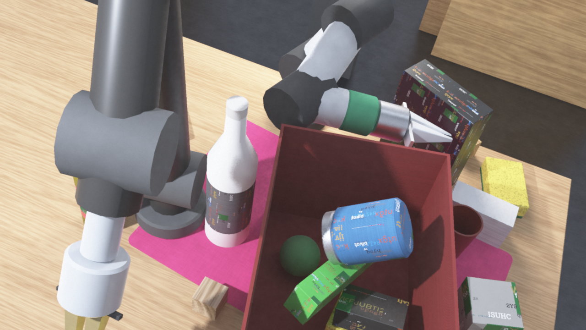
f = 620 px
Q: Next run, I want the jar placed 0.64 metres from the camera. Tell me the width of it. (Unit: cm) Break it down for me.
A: Distance ≈ 82.0 cm
Endpoints: (362, 203), (371, 262)
Apparent size = √((371 - 362)² + (262 - 203)²) = 60 px
Actual size = distance · apparent size / focal length = 82.0 · 60 / 620 = 7.9 cm
